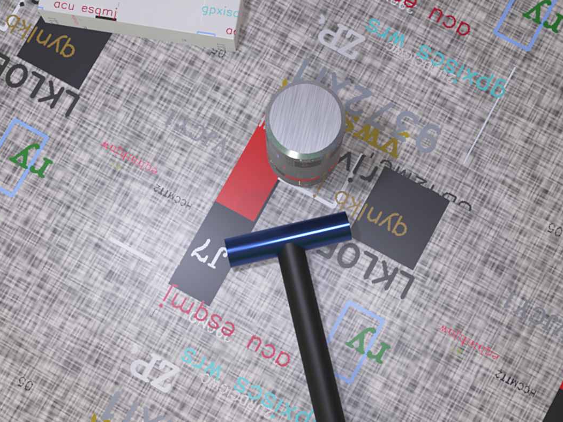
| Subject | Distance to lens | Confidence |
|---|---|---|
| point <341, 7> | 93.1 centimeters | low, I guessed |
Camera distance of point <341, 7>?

109.6 centimeters.

